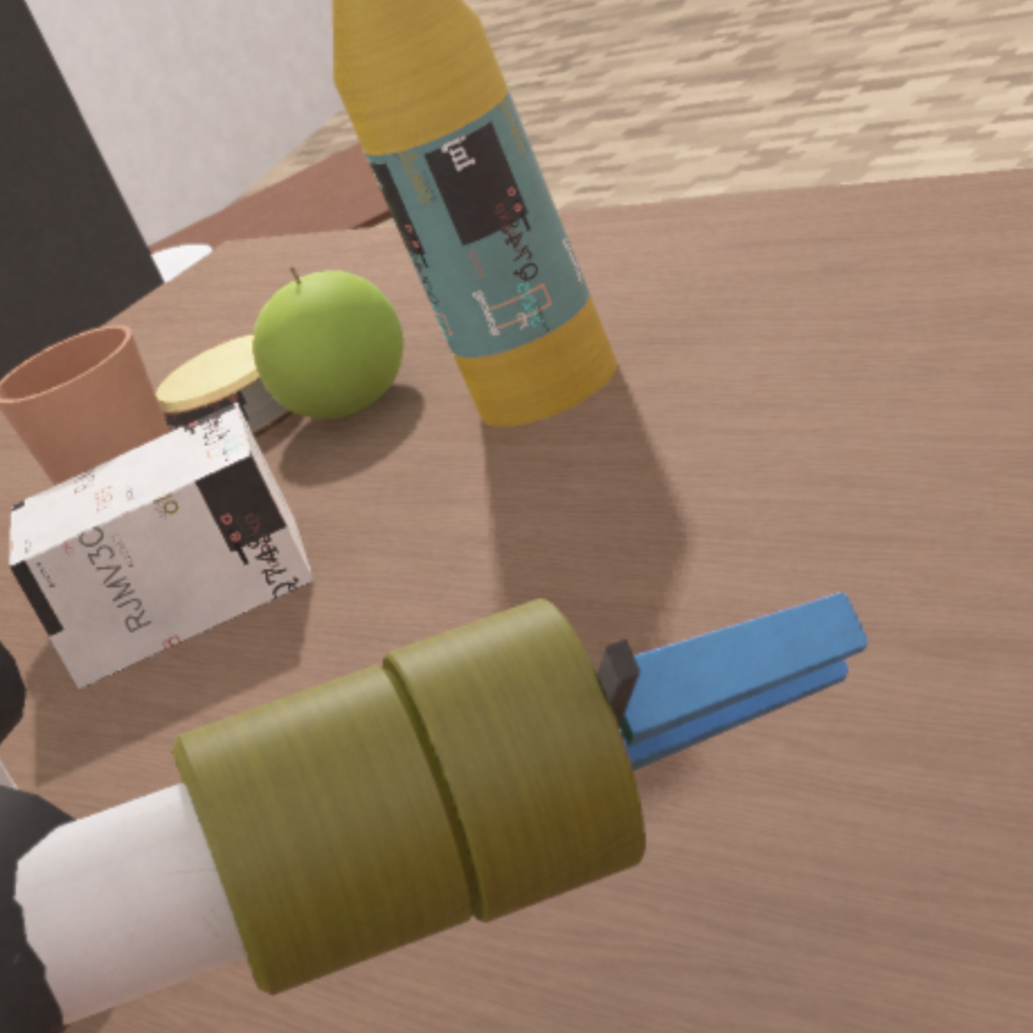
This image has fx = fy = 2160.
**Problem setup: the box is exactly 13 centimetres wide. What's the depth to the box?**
102.4 centimetres

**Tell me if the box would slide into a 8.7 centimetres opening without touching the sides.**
no

